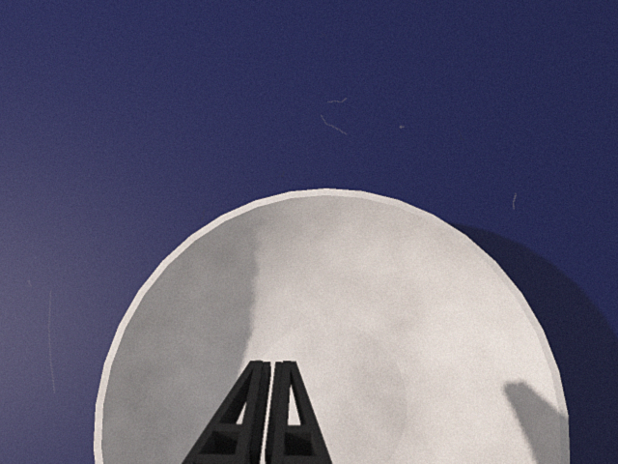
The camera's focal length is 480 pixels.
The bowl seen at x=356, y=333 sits 23.3cm from the camera.
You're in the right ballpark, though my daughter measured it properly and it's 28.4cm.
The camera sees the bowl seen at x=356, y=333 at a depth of 28.4cm.
